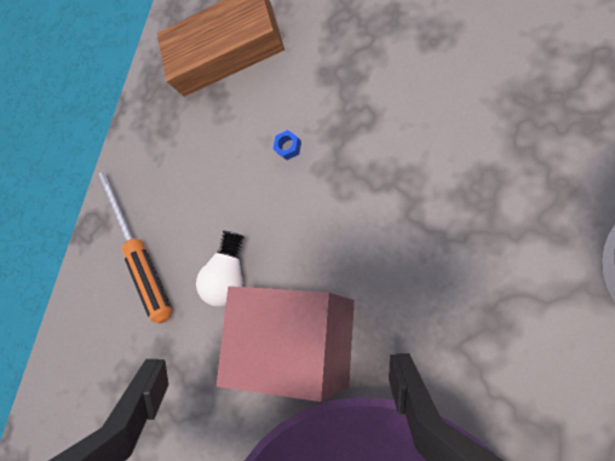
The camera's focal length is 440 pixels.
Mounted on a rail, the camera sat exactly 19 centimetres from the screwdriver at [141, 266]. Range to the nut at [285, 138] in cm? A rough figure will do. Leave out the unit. 19
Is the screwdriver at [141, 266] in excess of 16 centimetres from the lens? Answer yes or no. yes
